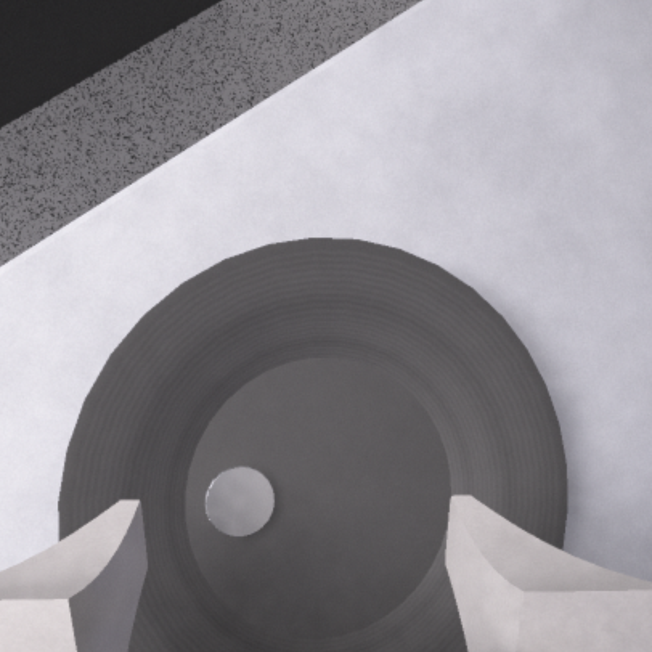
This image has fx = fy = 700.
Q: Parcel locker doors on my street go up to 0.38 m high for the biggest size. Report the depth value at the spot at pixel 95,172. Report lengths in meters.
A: ~1.03 m.
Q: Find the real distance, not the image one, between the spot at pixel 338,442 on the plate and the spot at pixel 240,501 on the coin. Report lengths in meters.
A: ~0.03 m.
